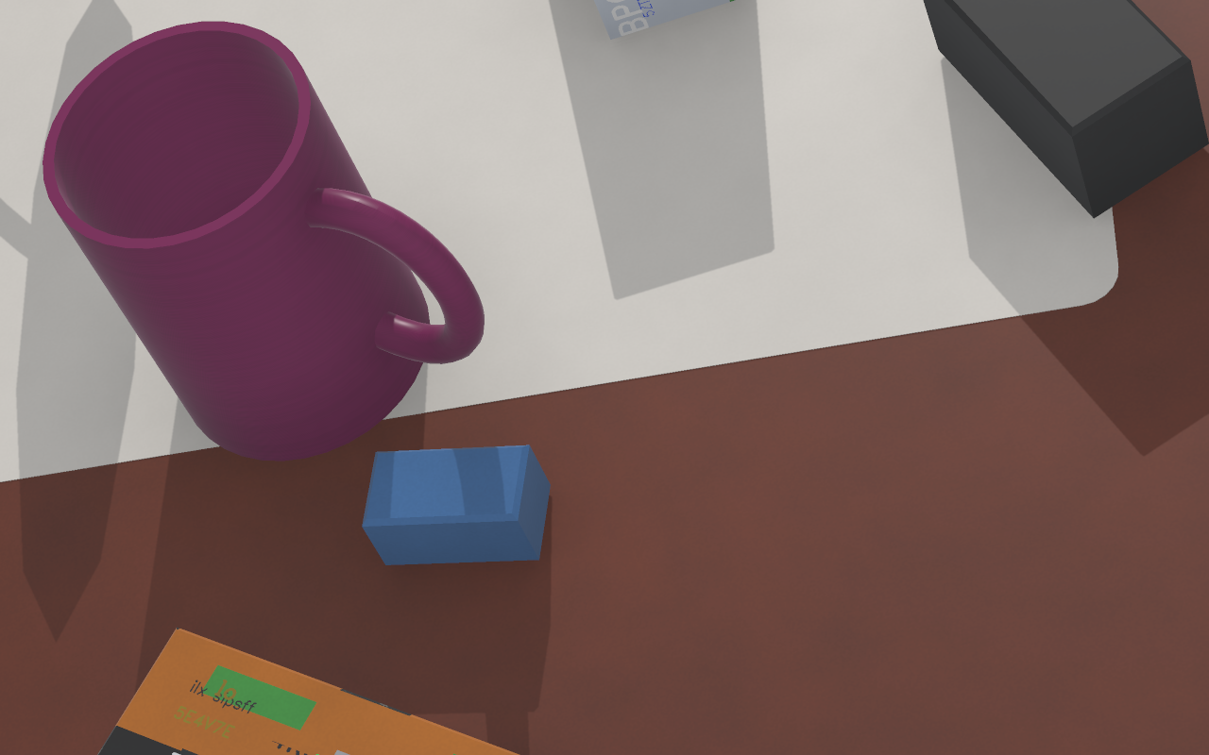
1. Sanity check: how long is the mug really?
approx. 12 cm
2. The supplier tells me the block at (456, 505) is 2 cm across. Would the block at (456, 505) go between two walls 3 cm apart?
yes
